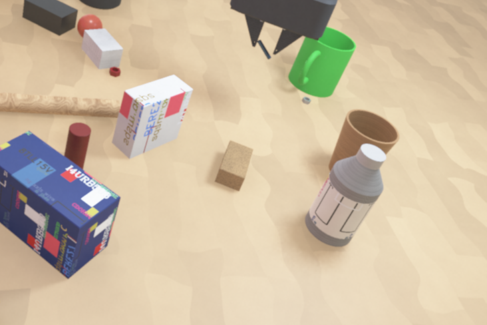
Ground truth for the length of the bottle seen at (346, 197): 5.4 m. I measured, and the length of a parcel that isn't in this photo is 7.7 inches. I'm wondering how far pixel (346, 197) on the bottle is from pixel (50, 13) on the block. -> 21.7 inches
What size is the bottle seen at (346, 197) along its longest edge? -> 5.4 m can't be right. It looks like about 5.4 inches.
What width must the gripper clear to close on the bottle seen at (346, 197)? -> 2.3 inches
